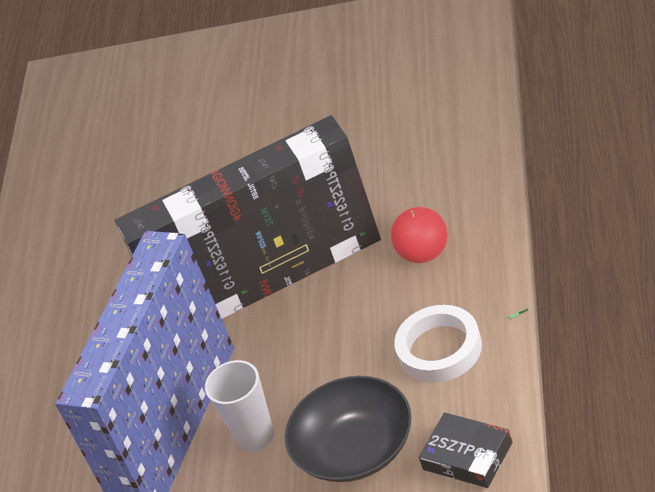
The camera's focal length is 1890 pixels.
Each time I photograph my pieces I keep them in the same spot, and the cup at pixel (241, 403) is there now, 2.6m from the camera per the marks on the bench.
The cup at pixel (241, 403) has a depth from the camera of 2.6m.
